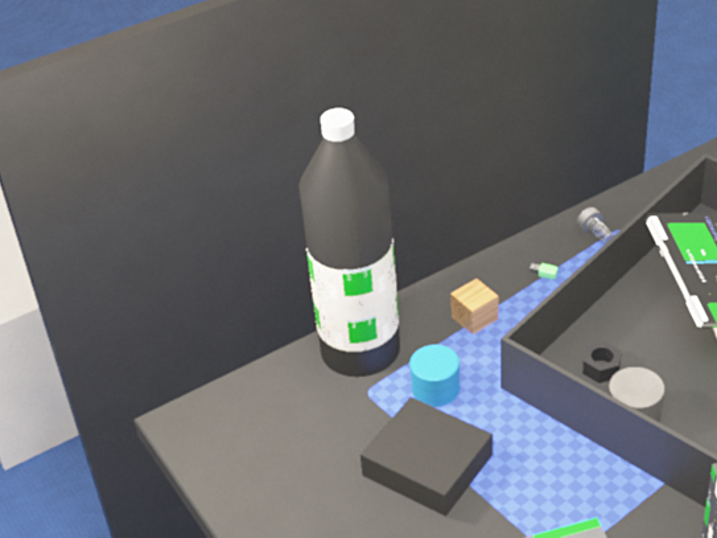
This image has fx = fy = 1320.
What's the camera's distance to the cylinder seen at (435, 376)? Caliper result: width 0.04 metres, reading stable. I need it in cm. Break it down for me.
True span: about 4.0 cm, as given
Opposite edges: (411, 376), (458, 376)
Span in the image = 458 - 411 = 47 px
Depth = focal length * true span / span in the image = 1320 * 4.0 / 47 = 112.3 cm
